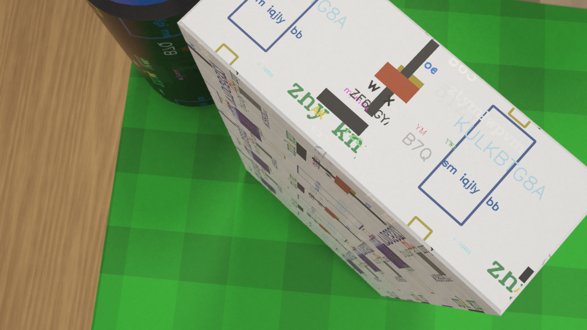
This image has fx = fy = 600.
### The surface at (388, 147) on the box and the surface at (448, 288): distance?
39 mm.

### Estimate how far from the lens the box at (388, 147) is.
125 mm.

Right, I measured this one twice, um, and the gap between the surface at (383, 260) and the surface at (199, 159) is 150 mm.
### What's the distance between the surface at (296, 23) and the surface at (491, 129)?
48 mm.

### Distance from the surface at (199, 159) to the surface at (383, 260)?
150 mm.

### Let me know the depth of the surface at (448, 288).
140 mm.

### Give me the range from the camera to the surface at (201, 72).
164 mm.

